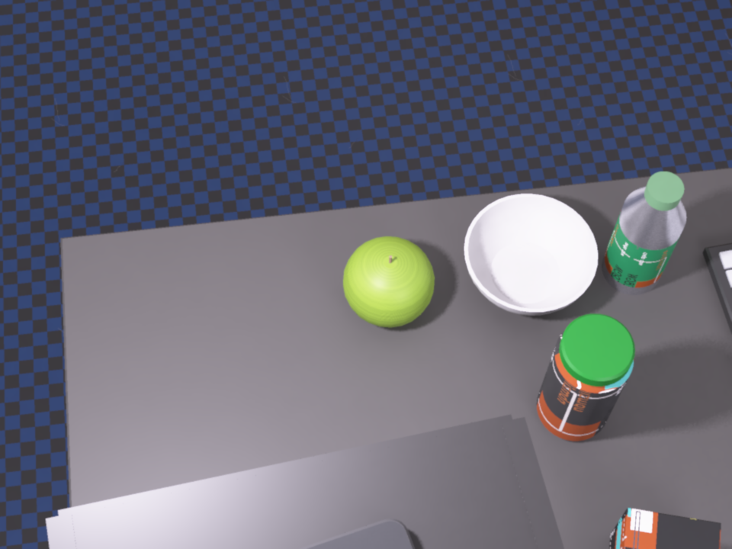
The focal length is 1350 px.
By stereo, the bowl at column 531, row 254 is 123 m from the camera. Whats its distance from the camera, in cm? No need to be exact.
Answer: About 123cm, going by the photo. Is 123 m a typo?
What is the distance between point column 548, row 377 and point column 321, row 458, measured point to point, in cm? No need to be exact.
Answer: 36cm.
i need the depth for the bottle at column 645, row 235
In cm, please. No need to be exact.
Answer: 113cm.
